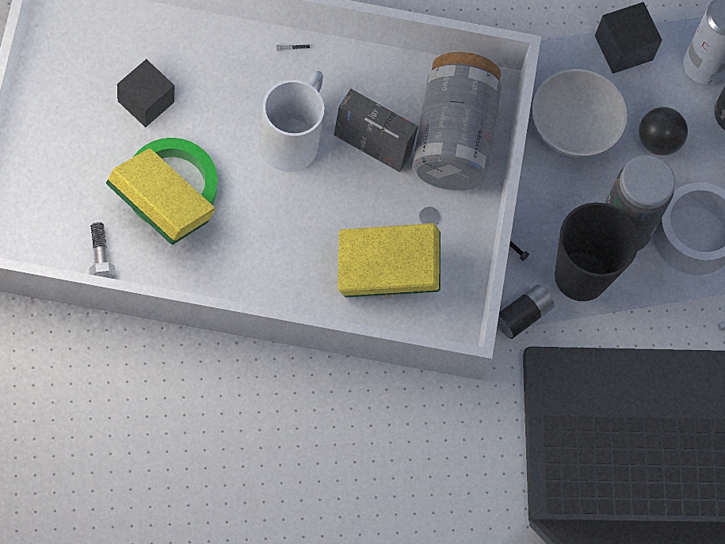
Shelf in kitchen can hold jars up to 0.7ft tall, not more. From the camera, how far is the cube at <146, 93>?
roughly 8.6ft

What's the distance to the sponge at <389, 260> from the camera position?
roughly 8.5ft

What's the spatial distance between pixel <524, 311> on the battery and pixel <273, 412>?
roughly 1ft

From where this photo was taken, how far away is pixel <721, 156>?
roughly 8.9ft

